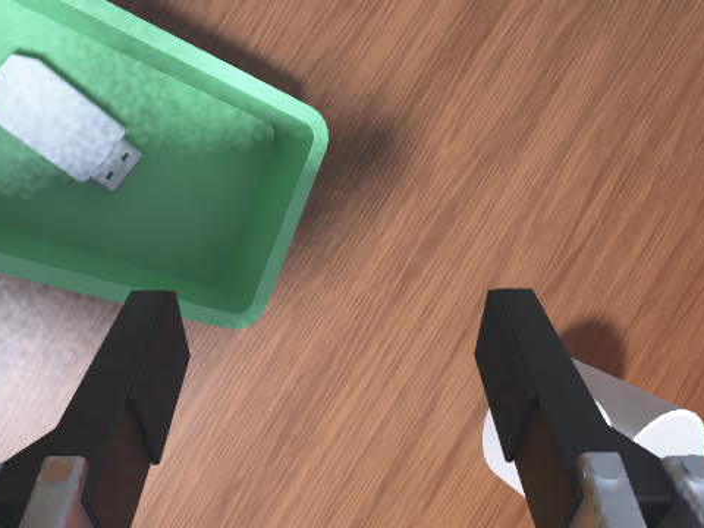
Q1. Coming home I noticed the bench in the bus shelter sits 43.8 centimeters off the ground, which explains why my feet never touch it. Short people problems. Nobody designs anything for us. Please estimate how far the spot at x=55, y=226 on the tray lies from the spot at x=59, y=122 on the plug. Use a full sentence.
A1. Measured in 3D, the distance from the spot at x=55, y=226 on the tray to the spot at x=59, y=122 on the plug is 3.7 centimeters.

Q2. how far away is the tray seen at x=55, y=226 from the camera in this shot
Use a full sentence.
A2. The tray seen at x=55, y=226 has a depth from the camera of 18.5 centimeters.

